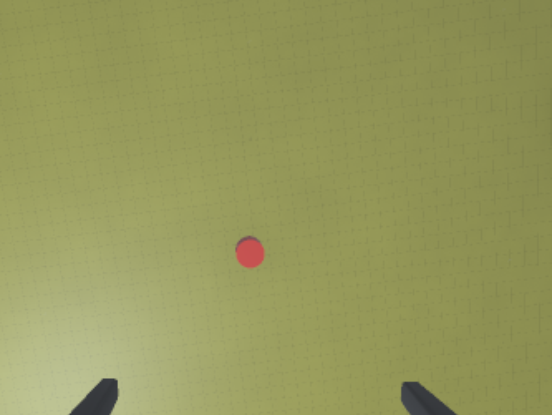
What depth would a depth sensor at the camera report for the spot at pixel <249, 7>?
I'd estimate 390 millimeters.
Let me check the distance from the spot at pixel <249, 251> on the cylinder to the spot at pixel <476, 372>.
It comes to 235 millimeters.
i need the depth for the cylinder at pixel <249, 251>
The depth is 382 millimeters.
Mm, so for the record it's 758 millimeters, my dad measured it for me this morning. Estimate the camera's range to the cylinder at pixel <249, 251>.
The answer is 758 millimeters.
